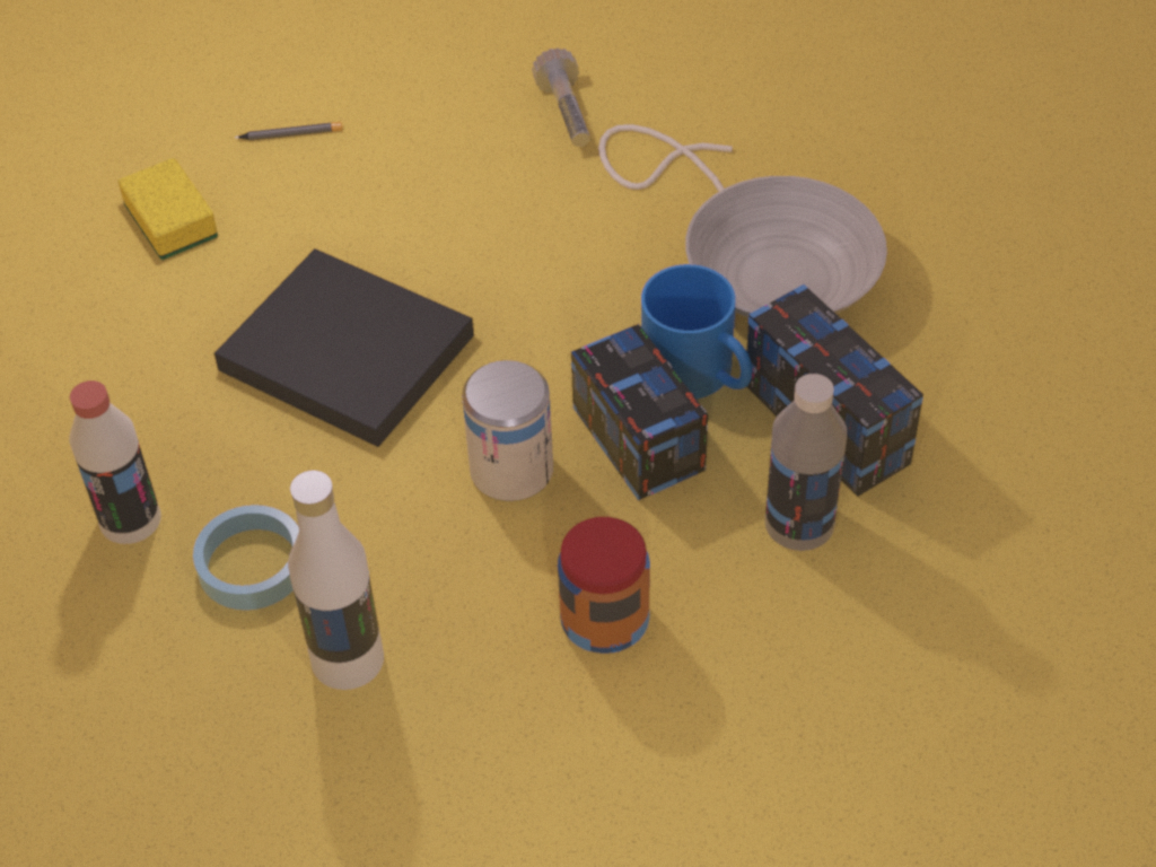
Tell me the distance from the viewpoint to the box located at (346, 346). 5.8 feet.
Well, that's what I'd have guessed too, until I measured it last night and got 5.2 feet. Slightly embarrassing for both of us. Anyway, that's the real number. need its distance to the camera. 5.2 feet.
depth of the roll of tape 4.9 feet.
